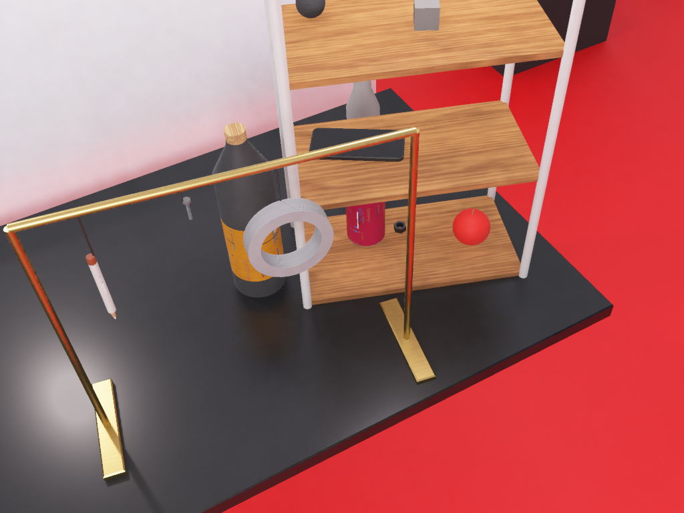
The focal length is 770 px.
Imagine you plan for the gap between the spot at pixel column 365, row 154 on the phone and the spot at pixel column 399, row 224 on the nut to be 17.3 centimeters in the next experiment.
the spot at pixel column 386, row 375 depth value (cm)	114.9
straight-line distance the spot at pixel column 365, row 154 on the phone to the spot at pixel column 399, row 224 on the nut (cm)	22.8
